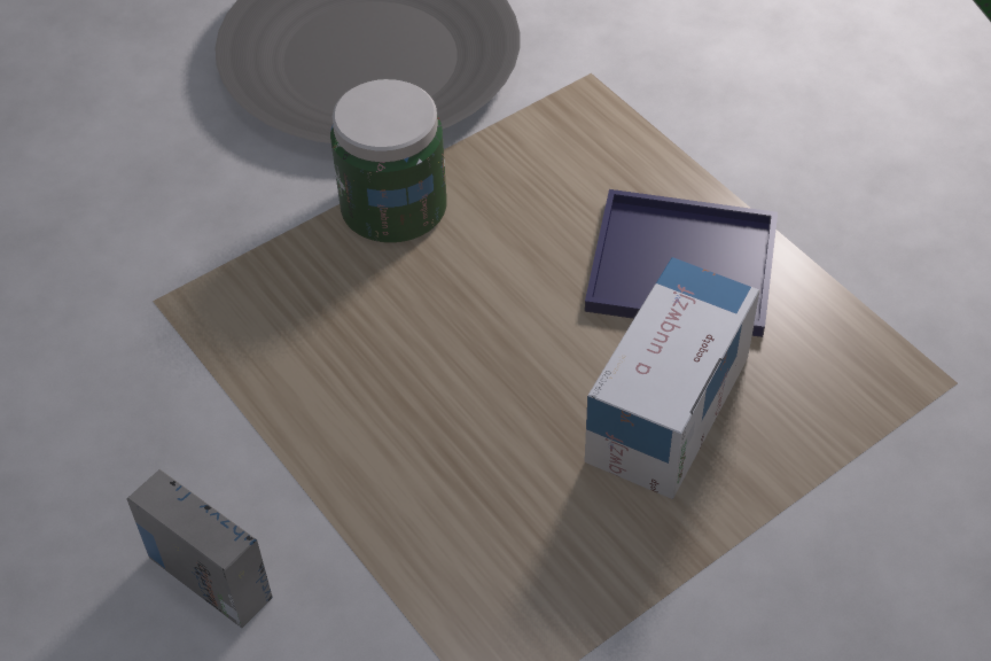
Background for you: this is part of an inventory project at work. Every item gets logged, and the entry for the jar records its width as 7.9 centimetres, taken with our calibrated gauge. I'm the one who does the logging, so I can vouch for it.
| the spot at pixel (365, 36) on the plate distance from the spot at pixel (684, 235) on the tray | 34.8 centimetres. |
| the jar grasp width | 7.9 centimetres. |
